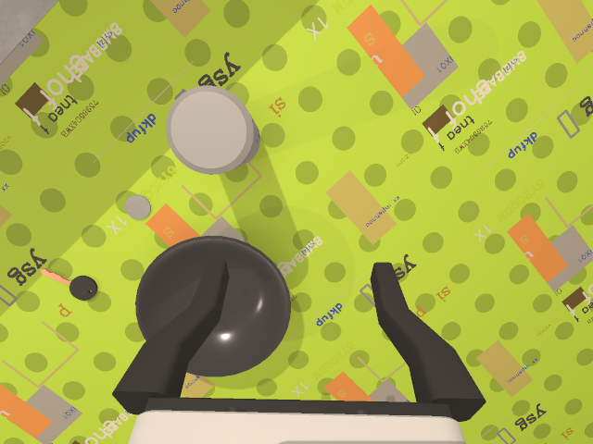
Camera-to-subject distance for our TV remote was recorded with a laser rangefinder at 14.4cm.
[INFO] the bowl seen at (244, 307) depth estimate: 36.5cm.
